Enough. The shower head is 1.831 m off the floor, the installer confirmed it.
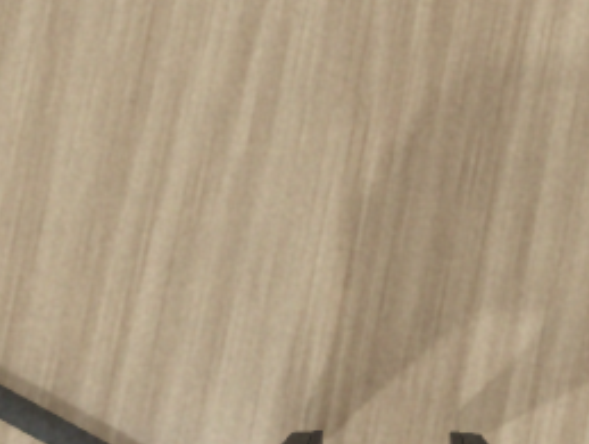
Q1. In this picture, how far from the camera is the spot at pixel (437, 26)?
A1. 0.128 m

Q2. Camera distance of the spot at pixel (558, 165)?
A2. 0.121 m

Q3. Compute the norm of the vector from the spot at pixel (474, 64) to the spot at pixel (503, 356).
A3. 0.07 m

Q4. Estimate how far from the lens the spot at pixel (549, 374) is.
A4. 0.116 m

